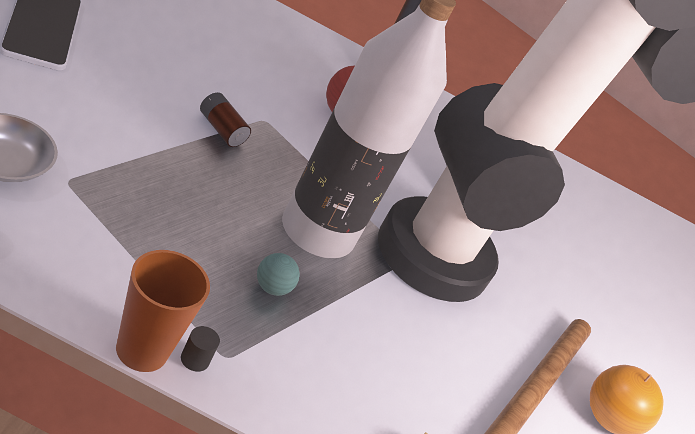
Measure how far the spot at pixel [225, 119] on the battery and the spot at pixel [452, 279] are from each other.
About 317 mm
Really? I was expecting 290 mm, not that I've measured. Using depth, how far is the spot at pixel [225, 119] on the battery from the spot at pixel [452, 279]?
About 317 mm
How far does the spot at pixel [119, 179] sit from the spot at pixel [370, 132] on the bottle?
About 274 mm
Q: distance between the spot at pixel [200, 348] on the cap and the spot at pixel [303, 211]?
About 229 mm
